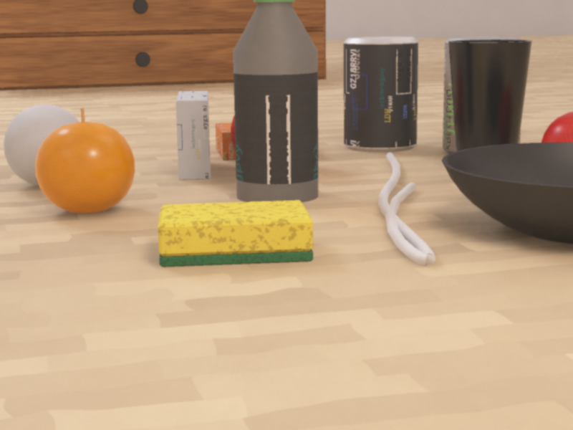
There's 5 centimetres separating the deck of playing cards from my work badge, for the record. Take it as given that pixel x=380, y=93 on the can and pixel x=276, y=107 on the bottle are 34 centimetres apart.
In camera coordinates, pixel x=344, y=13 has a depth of 515 centimetres.
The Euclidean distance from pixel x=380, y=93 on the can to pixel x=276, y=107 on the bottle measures 34 centimetres.
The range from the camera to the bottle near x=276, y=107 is 90 centimetres.
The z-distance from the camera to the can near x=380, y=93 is 121 centimetres.
